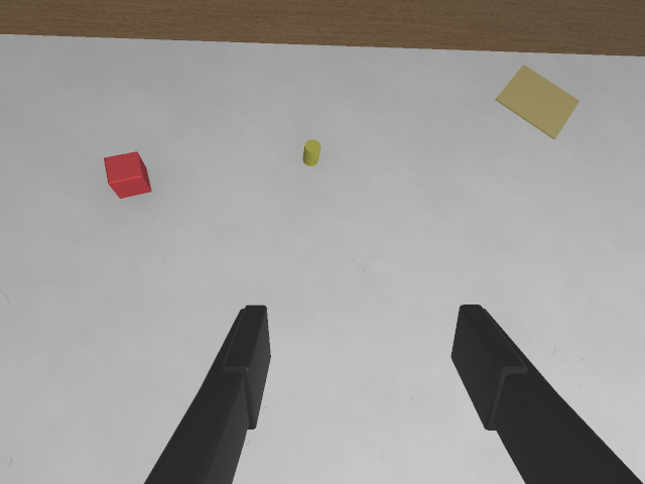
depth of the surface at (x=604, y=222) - 36.8 centimetres.
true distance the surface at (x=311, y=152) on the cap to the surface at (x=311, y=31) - 142.2 centimetres.
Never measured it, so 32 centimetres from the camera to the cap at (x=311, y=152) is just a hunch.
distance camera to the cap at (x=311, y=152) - 32.2 centimetres.
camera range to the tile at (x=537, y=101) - 42.2 centimetres.
